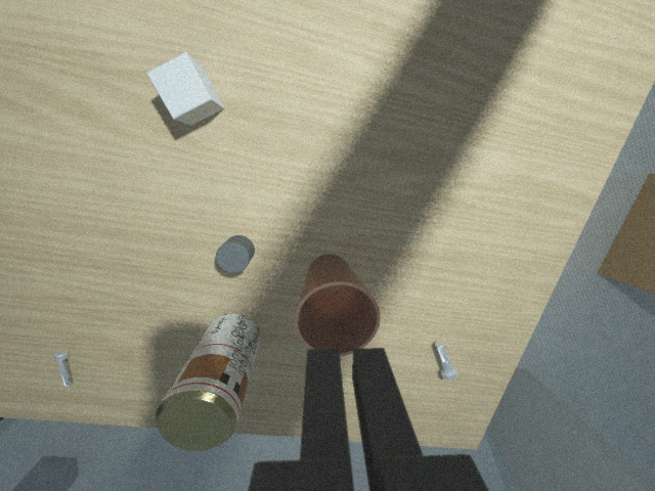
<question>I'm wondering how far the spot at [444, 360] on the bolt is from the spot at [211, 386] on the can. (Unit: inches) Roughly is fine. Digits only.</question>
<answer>11</answer>
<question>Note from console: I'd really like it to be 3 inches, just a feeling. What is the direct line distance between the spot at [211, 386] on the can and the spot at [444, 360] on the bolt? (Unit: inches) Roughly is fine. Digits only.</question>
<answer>11</answer>
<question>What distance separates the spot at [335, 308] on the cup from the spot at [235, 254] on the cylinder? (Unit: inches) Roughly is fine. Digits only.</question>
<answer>5</answer>
